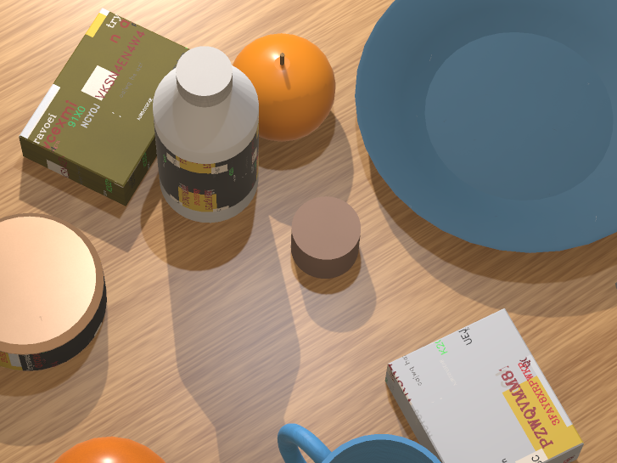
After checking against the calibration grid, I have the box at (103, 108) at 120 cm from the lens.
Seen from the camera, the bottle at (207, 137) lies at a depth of 111.6 cm.
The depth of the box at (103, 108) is 120 cm.
